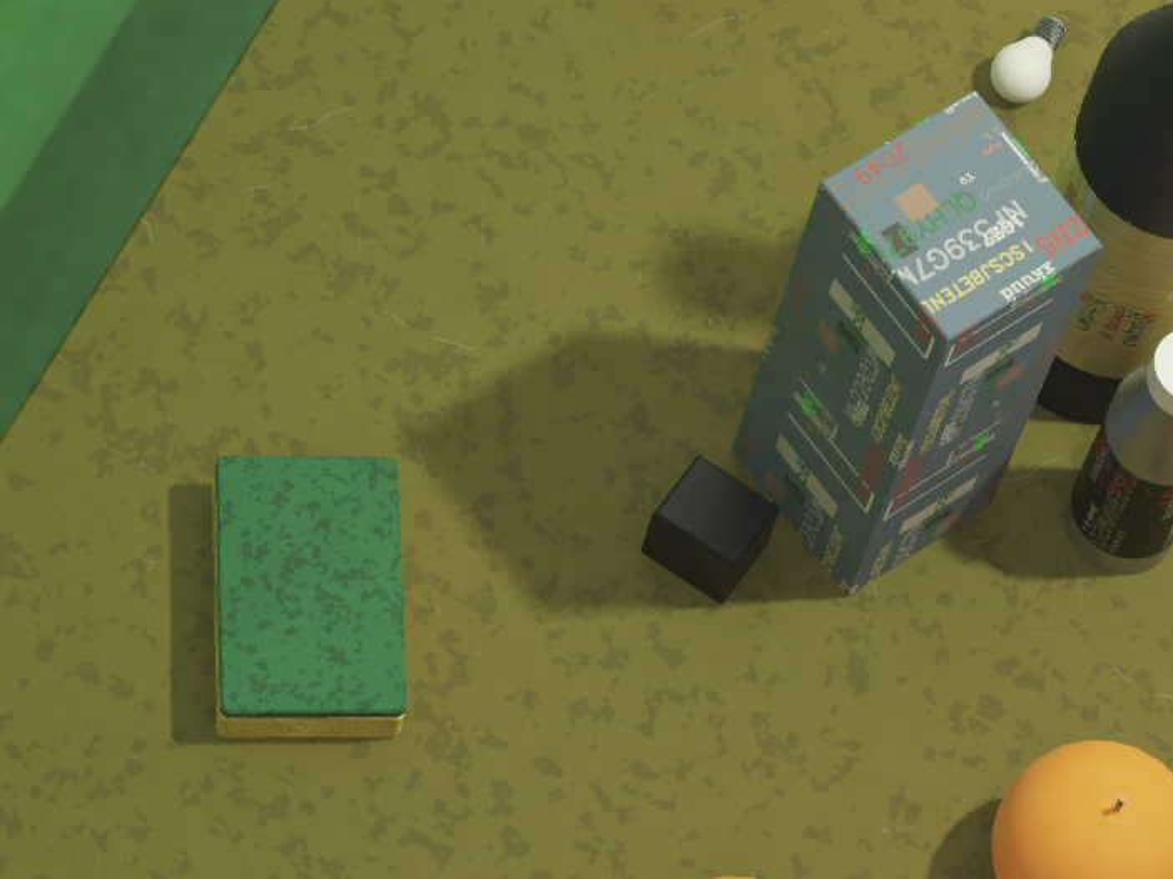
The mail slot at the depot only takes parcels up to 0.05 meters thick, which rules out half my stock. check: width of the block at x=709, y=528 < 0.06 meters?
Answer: Yes
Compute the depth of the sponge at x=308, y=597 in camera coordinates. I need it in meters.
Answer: 1.94 meters
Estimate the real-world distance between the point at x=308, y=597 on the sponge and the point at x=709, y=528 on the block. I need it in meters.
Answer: 0.15 meters
